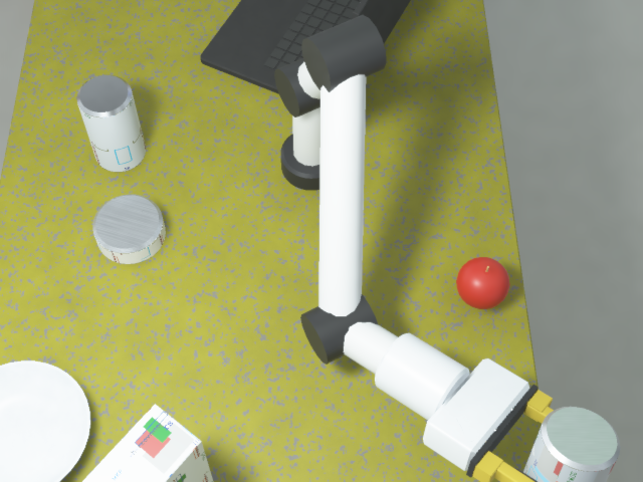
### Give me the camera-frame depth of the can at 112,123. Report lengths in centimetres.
114.7

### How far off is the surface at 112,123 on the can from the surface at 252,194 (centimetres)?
19.8

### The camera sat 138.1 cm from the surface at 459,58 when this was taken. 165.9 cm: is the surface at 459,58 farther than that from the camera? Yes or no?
No.

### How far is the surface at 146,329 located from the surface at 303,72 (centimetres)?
36.4

